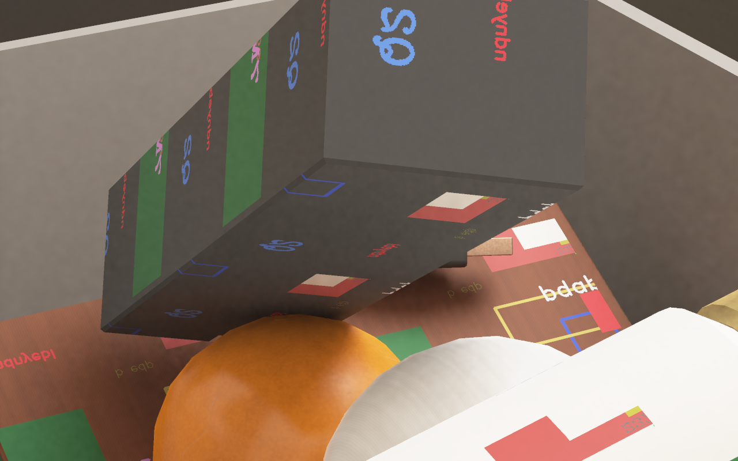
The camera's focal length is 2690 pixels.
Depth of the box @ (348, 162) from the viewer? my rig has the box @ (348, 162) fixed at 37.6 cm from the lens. 37.6 cm
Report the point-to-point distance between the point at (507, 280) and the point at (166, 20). 9.6 cm
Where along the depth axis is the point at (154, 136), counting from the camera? 59.9 cm
